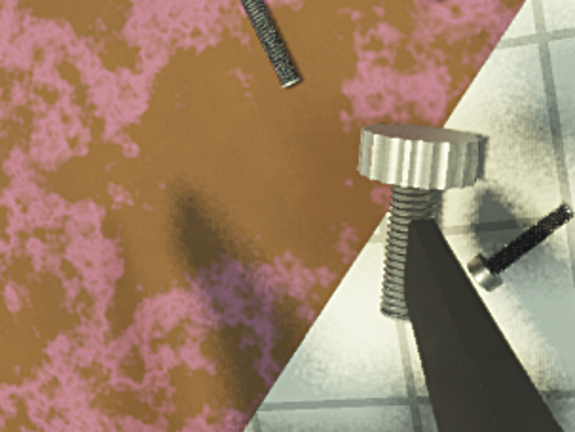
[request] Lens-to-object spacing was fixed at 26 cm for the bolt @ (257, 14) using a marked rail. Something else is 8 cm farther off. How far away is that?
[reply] 34 cm
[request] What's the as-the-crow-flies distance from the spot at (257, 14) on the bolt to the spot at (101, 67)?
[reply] about 6.3 cm
